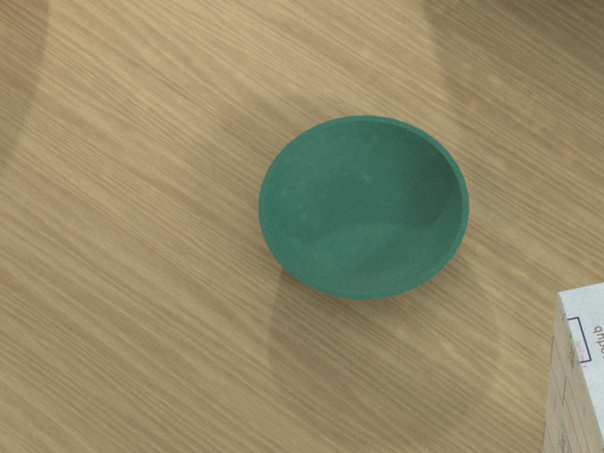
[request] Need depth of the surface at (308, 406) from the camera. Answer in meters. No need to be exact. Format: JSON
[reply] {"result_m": 1.3}
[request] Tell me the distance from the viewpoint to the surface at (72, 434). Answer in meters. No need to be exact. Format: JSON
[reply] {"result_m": 1.3}
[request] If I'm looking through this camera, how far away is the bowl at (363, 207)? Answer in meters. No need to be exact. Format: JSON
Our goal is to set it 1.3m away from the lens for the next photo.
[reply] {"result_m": 1.4}
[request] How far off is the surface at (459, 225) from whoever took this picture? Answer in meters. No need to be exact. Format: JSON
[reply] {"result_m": 1.4}
